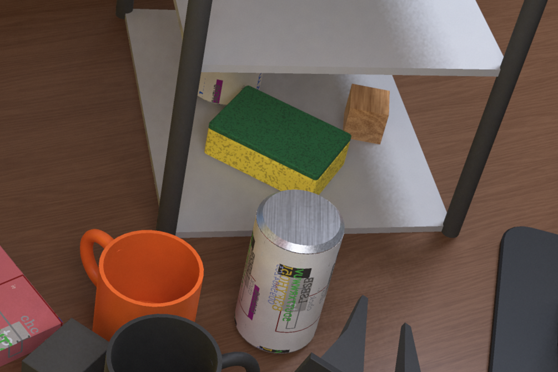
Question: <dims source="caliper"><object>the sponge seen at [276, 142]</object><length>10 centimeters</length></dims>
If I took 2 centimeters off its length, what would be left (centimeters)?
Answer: 8 centimeters.

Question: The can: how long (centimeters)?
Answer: Approx. 11.3 centimeters.

